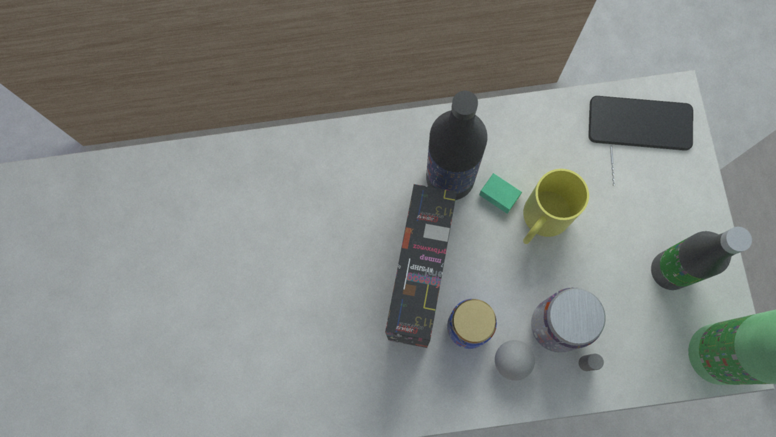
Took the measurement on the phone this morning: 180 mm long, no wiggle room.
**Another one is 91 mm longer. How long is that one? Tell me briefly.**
That would be 271 mm.

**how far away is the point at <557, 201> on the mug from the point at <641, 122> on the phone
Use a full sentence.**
Measured in 3D, the distance from the point at <641, 122> on the phone to the point at <557, 201> on the mug is 208 mm.

